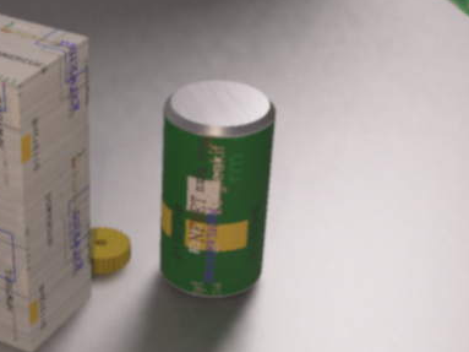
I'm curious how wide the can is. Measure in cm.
6.4 centimetres.
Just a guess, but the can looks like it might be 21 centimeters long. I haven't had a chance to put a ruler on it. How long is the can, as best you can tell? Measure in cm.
13.2 centimetres.
